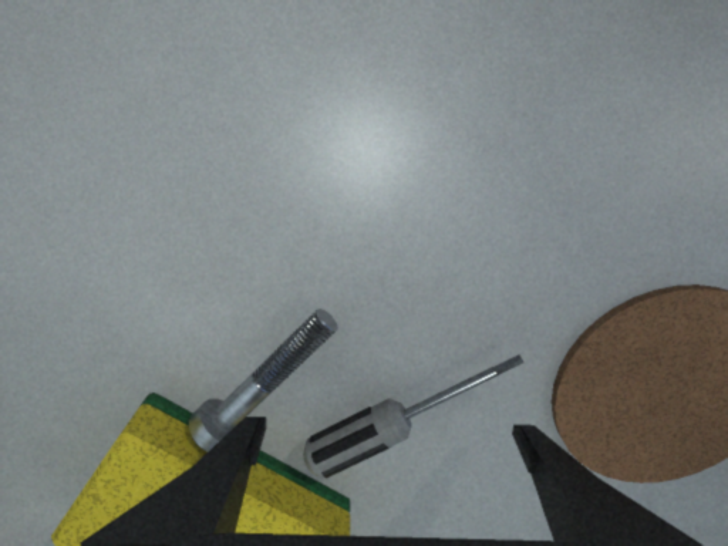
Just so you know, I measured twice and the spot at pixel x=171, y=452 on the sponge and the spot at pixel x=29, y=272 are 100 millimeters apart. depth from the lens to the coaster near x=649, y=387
222 millimeters from the camera.
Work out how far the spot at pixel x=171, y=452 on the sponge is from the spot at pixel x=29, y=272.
I get 100 millimeters.
